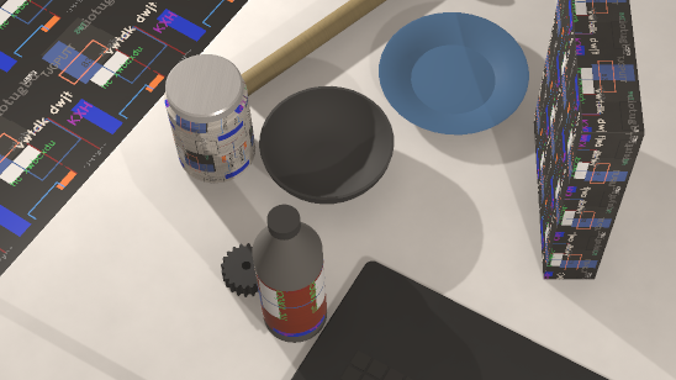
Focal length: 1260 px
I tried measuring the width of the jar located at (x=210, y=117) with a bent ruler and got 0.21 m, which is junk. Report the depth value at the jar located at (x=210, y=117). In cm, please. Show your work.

Physical size ≈ 8.2 cm
Edges: (171, 126), (249, 110)
Size in pixels = √((249 - 171)² + (126 - 110)²) = 80 px
Distance from the camera = focal length · physical size / size in pixels = 1260 · 8.2 / 80 = 129.2 cm
